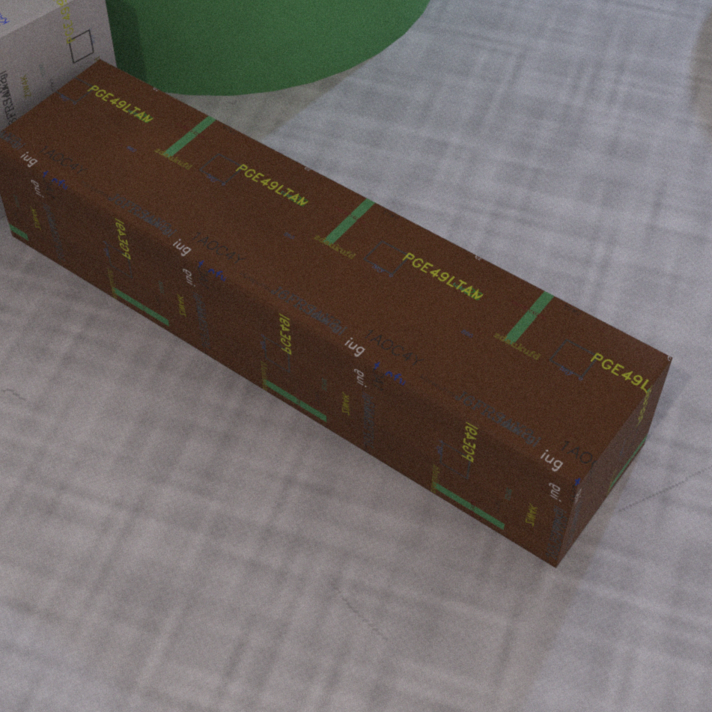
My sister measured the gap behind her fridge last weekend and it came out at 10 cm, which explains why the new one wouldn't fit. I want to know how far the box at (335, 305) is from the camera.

around 32.6 cm

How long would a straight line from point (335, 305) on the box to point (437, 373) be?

around 3.4 cm

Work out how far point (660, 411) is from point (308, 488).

around 10.1 cm

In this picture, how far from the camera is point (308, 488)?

around 33.9 cm

